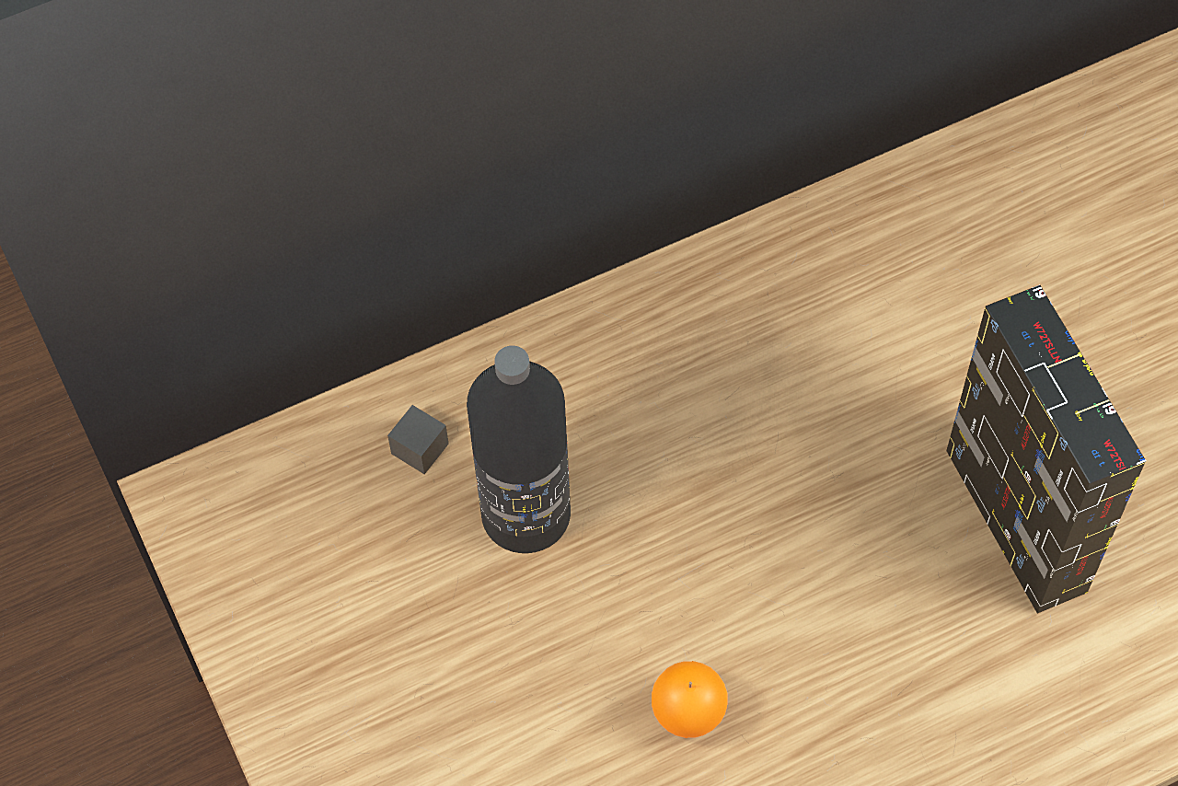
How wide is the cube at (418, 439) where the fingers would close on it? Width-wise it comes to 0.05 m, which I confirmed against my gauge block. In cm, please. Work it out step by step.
True size = 5.0 cm (as stated)
So the width is 5.0 cm.
